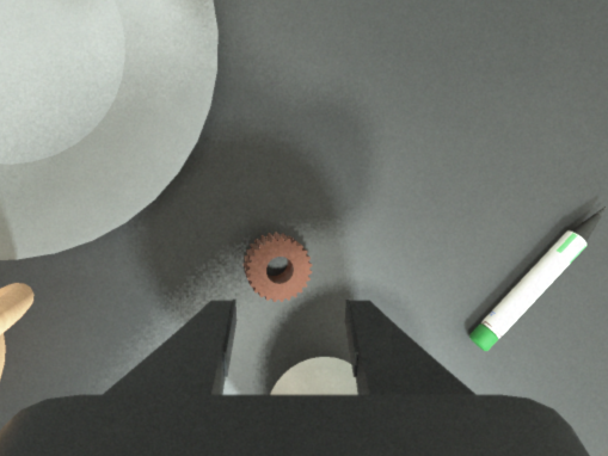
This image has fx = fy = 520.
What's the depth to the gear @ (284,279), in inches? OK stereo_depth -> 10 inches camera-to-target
10 inches.
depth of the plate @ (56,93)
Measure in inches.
8.9 inches.
